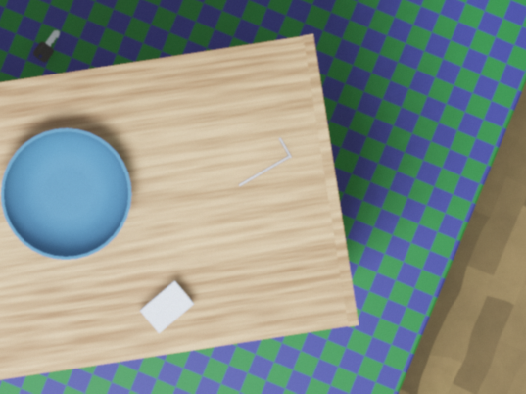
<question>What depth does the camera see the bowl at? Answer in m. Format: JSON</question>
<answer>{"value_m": 2.52}</answer>
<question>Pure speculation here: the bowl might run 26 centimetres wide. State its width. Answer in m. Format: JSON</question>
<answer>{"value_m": 0.13}</answer>
